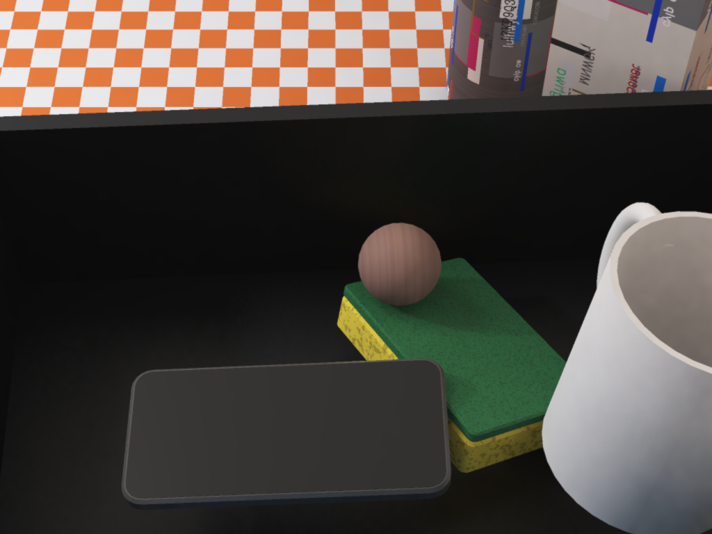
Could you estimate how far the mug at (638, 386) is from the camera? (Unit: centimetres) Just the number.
52.6
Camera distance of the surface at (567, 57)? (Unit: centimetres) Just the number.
68.8
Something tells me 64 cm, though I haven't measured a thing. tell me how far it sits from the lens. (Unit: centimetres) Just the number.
68.8
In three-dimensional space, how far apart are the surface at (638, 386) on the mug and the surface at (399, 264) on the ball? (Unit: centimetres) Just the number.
14.8
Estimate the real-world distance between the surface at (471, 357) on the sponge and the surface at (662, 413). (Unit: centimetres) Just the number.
13.1
